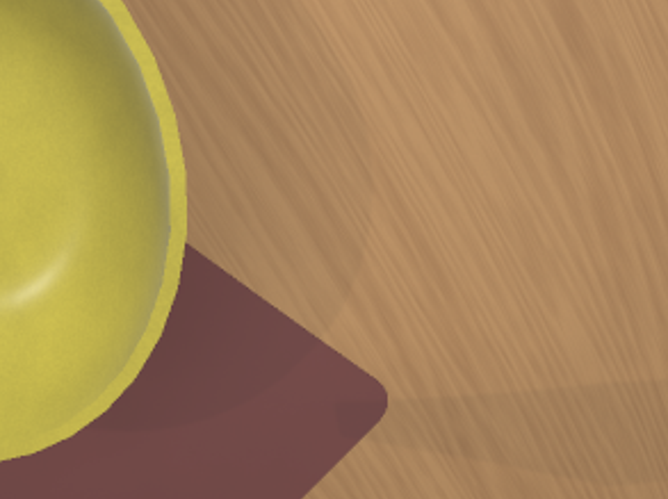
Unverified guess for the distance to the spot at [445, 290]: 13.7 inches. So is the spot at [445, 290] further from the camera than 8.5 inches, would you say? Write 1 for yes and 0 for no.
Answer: 0
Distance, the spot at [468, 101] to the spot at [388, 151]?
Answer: 0.8 inches
